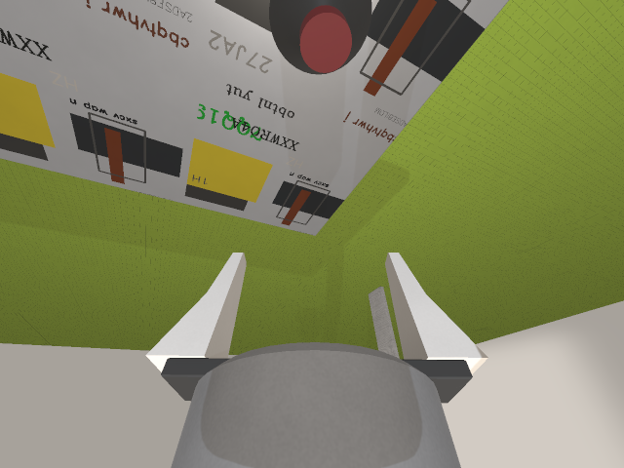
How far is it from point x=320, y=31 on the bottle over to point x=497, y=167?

About 1522 millimeters

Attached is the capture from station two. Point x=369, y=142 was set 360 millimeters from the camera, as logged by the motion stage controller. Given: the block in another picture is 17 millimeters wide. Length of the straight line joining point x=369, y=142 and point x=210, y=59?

About 208 millimeters

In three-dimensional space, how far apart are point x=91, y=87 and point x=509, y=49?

About 1147 millimeters

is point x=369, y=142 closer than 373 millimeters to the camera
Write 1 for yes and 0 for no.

1

